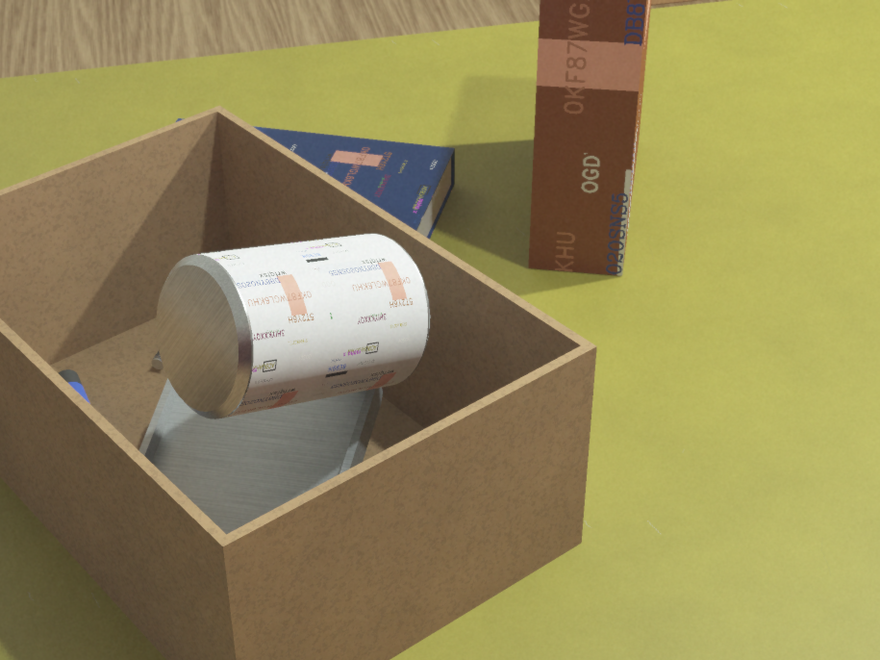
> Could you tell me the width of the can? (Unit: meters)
0.072 metres
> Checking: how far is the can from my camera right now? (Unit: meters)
0.682 metres
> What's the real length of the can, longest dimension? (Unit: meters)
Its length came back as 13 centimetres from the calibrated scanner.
0.13 metres
